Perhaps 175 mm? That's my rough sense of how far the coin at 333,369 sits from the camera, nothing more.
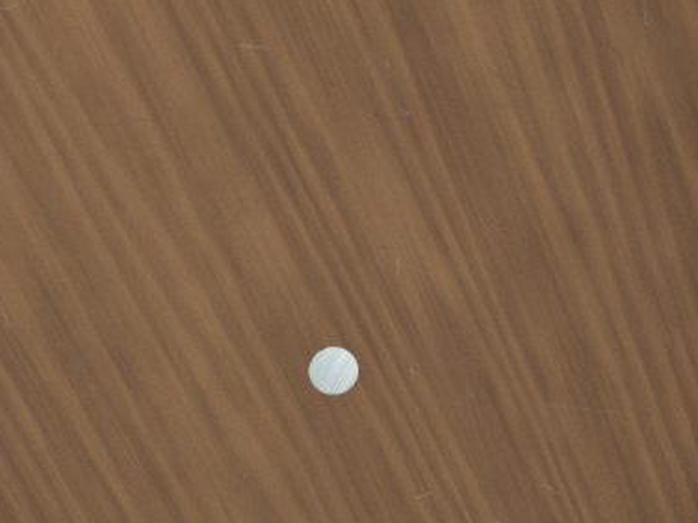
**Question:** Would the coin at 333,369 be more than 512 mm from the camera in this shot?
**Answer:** No

